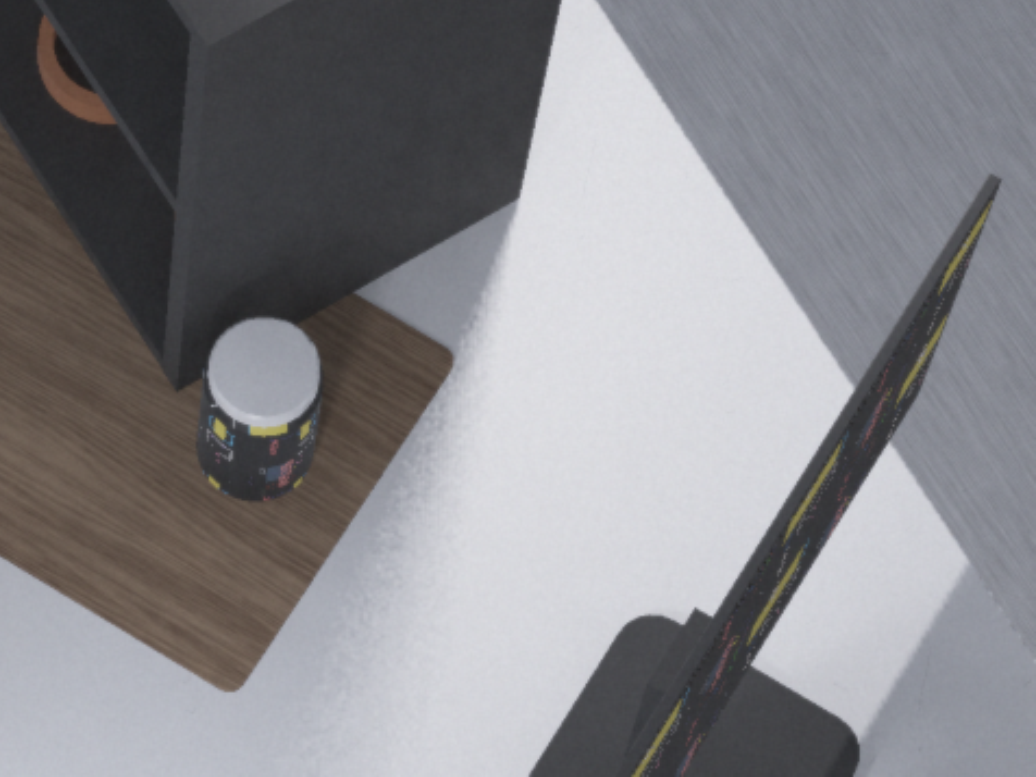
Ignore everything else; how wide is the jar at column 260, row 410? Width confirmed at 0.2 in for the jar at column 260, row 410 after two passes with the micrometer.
I think there's been a mix-up: it looks like 0.2 feet, not 0.2 in.
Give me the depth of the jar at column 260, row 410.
12.7 feet
